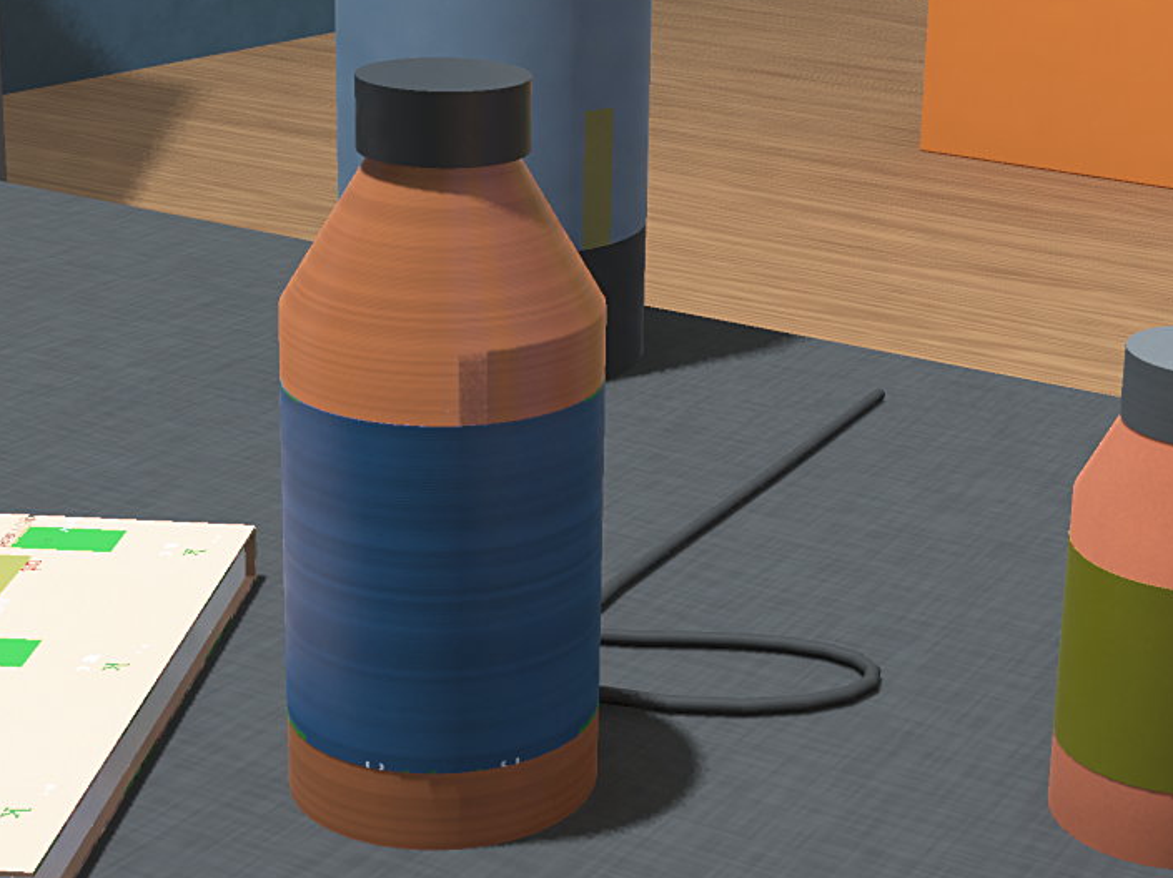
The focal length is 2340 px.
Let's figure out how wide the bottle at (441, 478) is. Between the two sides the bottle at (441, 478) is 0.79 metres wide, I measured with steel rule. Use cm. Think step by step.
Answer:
0.79 metres can't be right, so I'll go by the picture.
Depth: about 40.7 cm
Edge pixels: (282, 453), (603, 453)
Size in pixels = 603 - 282 = 321 px
Actual size = depth * size in pixels / focal length = 40.7 * 321 / 2340 = 5.6 cm
